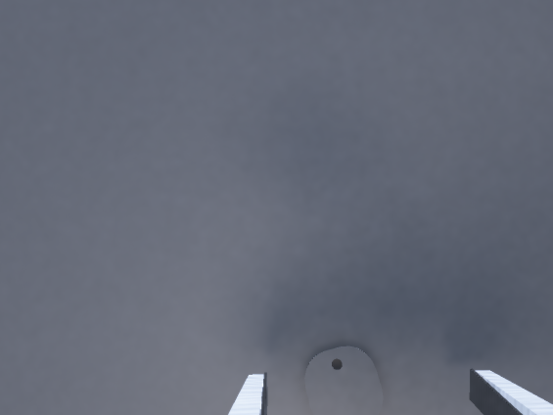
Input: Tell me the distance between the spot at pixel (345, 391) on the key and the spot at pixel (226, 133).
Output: 5 in
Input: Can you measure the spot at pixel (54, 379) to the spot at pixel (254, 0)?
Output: 8 in
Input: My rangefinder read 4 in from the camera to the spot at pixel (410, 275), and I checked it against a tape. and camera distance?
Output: 4 in
